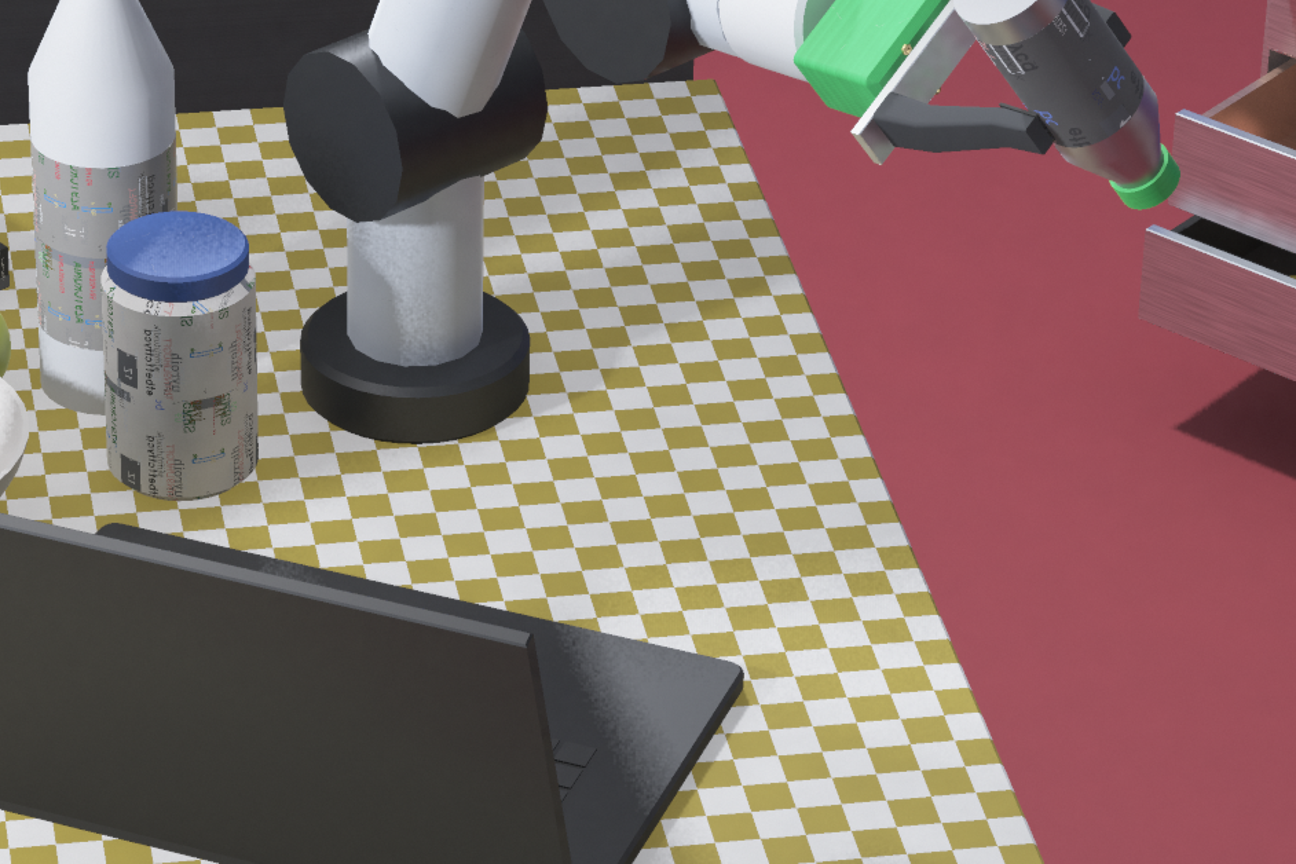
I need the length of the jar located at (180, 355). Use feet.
close to 0.5 ft
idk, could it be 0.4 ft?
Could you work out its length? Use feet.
Roughly 0.5 ft.
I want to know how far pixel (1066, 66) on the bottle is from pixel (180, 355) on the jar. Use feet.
About 1.8 ft, straight-line.
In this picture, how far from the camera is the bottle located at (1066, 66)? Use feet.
The bottle located at (1066, 66) sits about 7.5 ft away.
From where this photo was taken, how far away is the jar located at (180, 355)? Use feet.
I'd estimate 8.6 ft.
